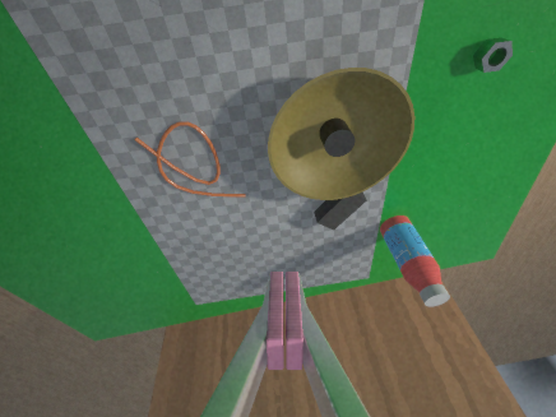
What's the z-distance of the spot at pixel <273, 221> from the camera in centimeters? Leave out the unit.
38.9
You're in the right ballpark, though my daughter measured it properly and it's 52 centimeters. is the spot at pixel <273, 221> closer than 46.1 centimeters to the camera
No.
